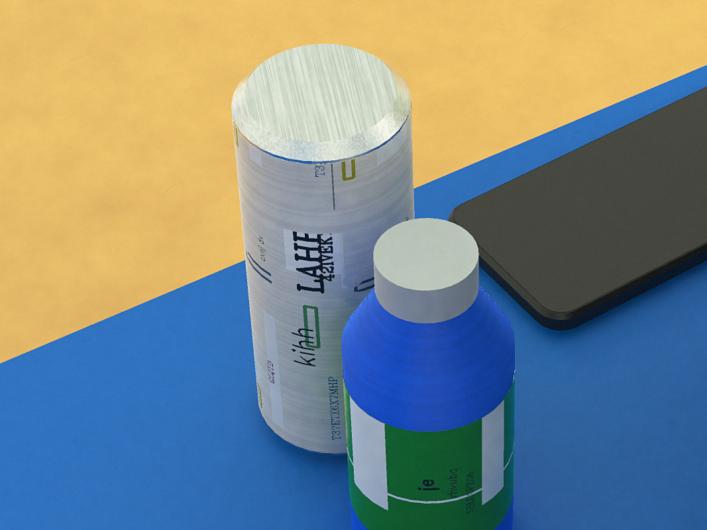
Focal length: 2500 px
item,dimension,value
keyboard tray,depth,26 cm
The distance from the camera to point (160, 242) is 181 cm.
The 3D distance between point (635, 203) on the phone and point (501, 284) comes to 6 cm.
